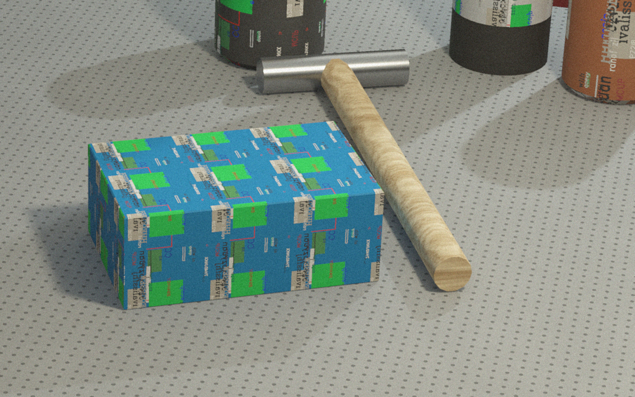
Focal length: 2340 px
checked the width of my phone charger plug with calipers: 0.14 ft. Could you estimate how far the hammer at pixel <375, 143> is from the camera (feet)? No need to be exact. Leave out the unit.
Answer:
5
